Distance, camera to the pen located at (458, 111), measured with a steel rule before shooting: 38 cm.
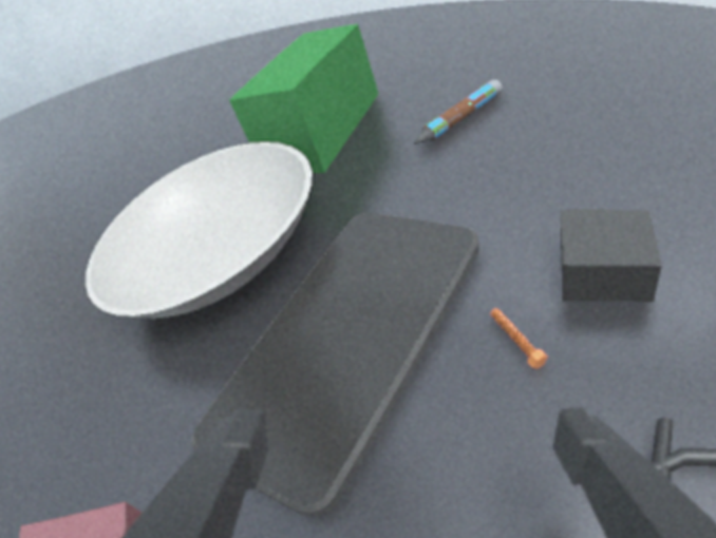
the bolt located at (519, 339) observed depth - 22.2 cm
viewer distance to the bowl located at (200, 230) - 36.9 cm
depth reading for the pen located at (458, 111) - 38 cm
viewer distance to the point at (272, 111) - 35.6 cm
